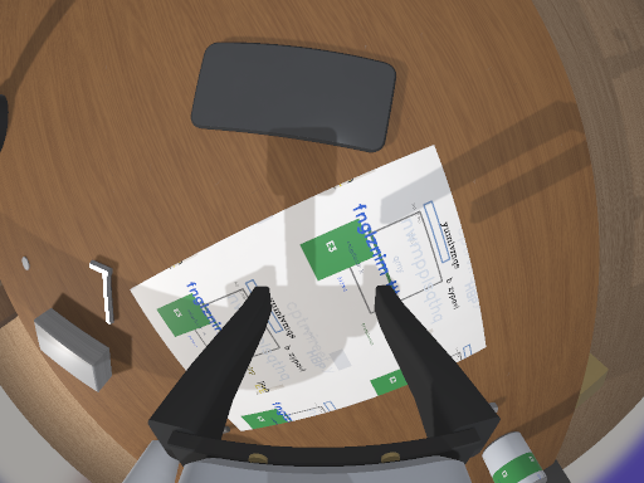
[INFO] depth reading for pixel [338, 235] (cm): 20.9
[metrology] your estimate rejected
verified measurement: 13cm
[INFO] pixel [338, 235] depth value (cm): 13
